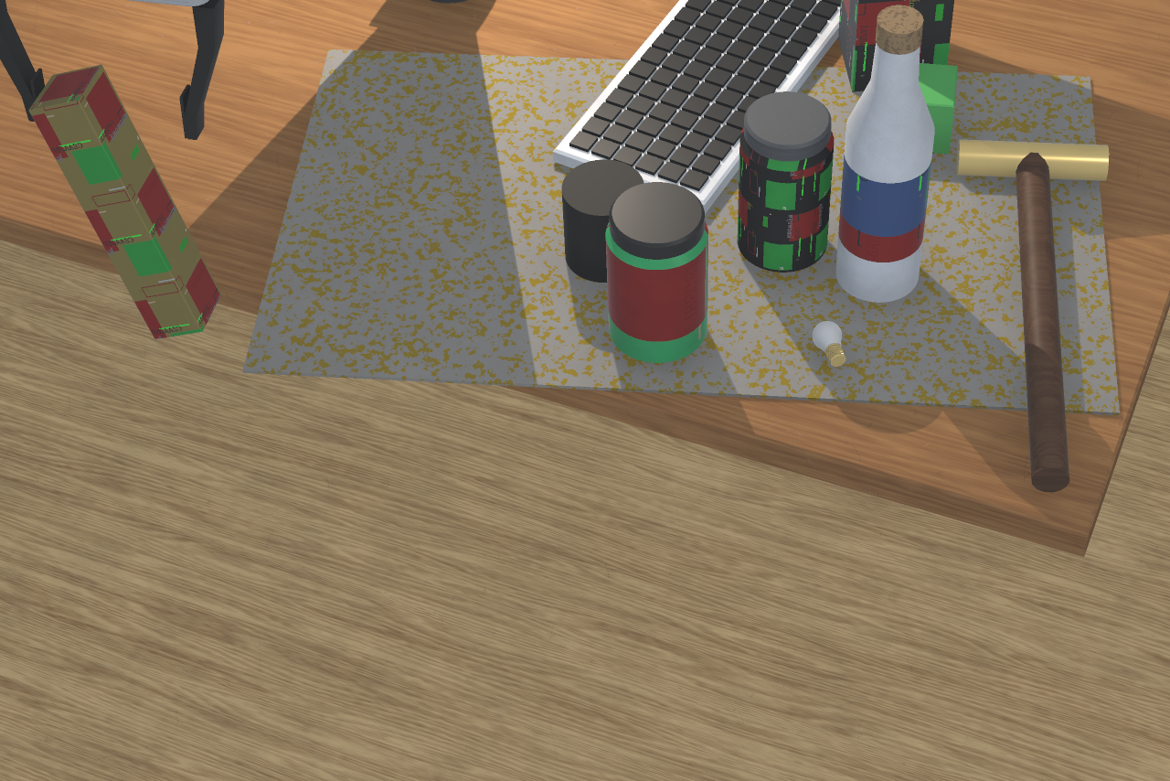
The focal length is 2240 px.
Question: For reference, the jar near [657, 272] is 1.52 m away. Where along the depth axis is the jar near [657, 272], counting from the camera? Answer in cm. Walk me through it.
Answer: Distance from the camera ≈ 152.0 cm (as stated)
Answer: 152.0 cm
